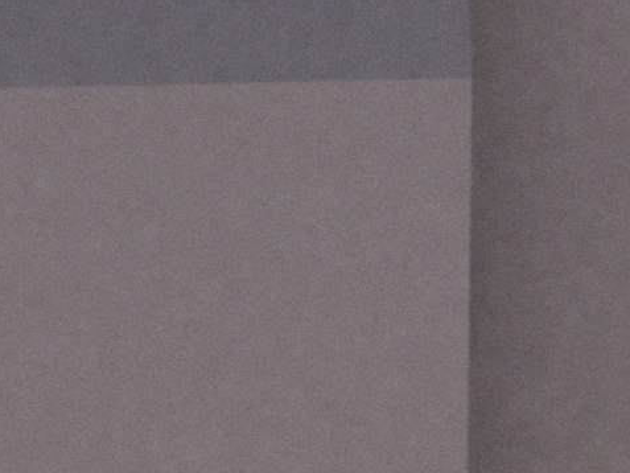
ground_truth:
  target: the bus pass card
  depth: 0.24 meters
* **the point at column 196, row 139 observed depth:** 0.416 meters.
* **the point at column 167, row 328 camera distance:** 0.449 meters.
